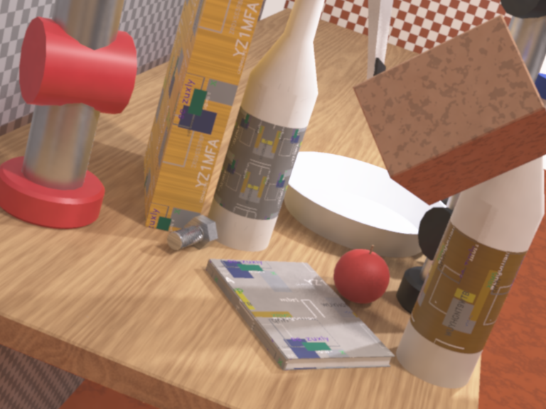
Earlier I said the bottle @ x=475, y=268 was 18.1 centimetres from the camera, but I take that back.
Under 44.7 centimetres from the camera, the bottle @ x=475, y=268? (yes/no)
No
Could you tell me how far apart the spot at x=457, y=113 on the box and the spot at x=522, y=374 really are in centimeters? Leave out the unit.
267.8
